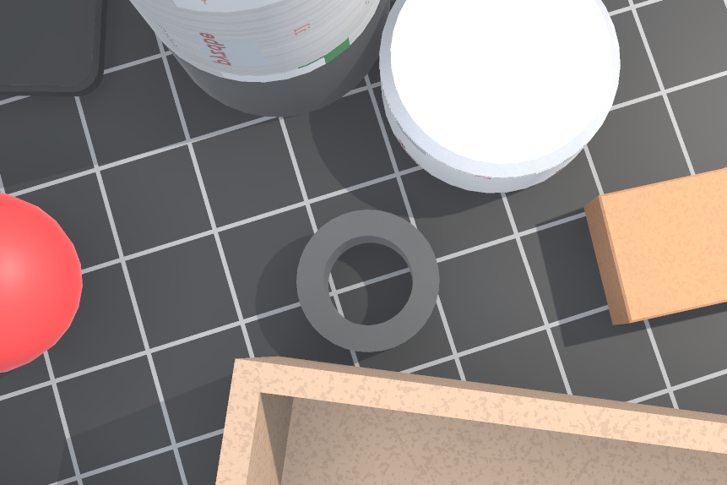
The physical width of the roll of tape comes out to 0.05 m.
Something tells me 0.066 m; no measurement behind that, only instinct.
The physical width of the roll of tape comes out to 0.05 m.
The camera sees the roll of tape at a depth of 0.279 m.
